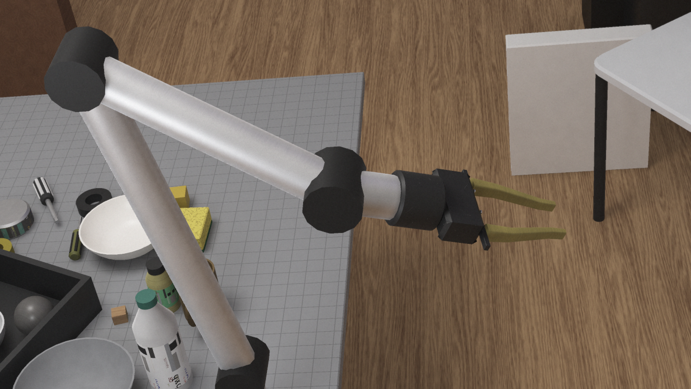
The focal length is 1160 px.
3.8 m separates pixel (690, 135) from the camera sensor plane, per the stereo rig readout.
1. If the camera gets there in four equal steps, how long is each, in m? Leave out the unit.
0.95
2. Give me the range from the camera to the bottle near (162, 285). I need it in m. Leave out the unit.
2.29
